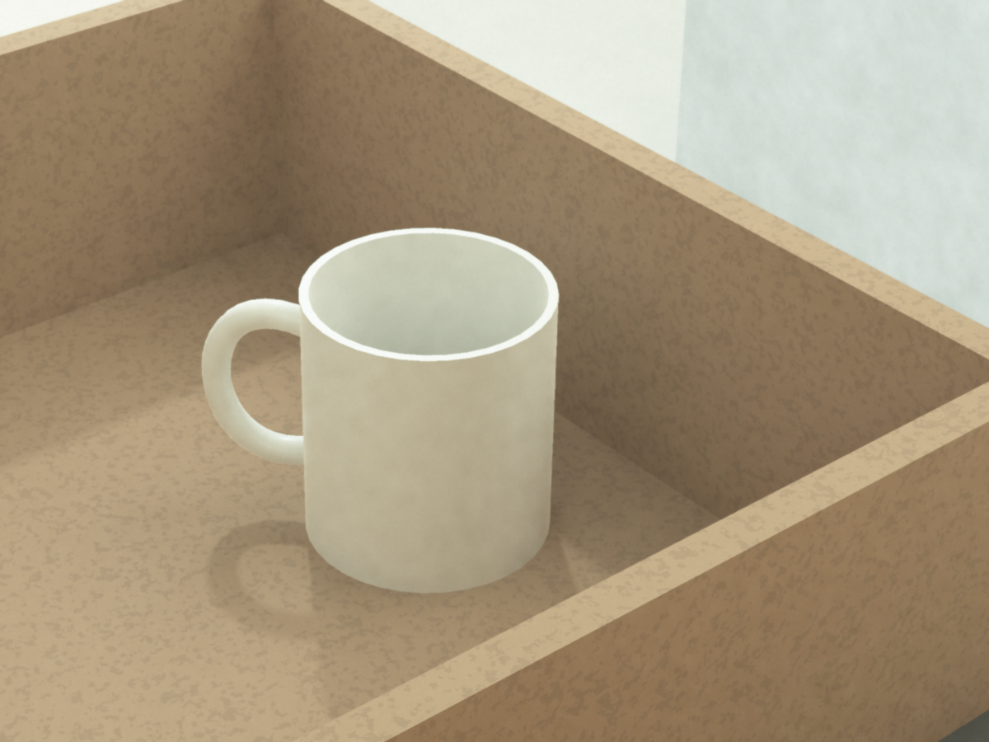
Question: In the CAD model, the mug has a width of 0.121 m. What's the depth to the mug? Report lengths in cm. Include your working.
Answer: Actual span = 12.1 cm (as stated)
Endpoints: (208, 402), (553, 415)
Apparent span = √((553 - 208)² + (415 - 402)²) = 345 px
Focal length ≈ 2440 px
Distance = focal length × actual span / apparent span = 2440 × 12.1 / 345 = 85.6 cm
